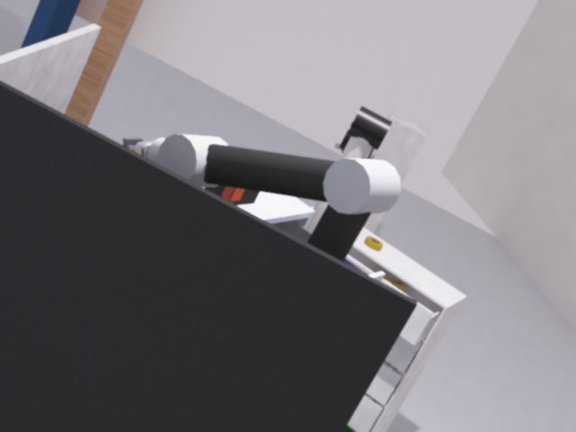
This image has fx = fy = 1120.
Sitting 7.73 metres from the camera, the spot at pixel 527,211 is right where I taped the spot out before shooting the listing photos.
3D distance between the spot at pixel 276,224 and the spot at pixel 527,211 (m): 5.05
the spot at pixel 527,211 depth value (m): 7.73
